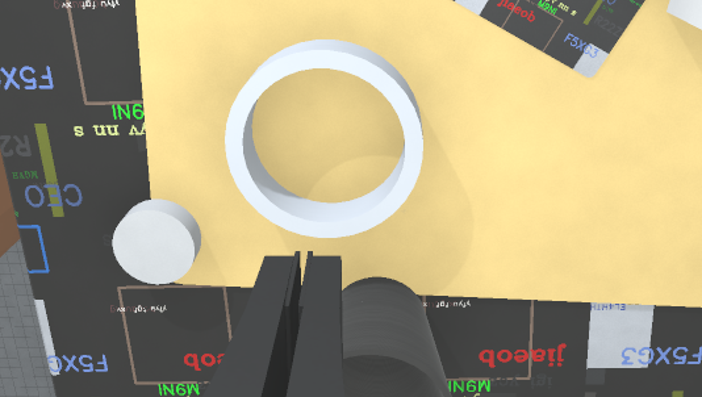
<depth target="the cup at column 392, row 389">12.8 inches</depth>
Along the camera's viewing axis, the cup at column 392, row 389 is 12.8 inches out.
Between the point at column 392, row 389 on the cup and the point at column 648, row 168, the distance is 5.4 inches.
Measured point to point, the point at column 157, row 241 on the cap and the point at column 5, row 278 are 32.4 inches apart.
